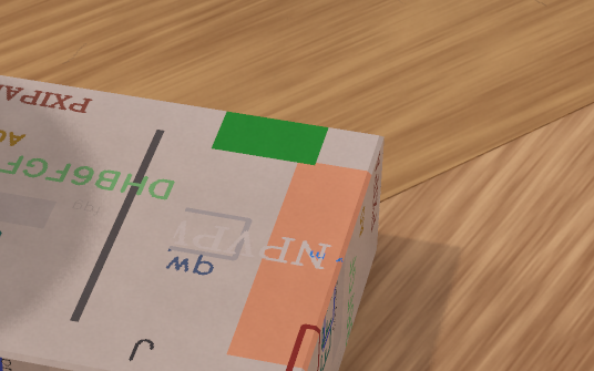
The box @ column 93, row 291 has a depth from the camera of 14.7 inches.
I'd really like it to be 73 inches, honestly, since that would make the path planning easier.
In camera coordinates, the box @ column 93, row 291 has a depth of 14.7 inches.
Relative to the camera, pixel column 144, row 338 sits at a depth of 14.3 inches.
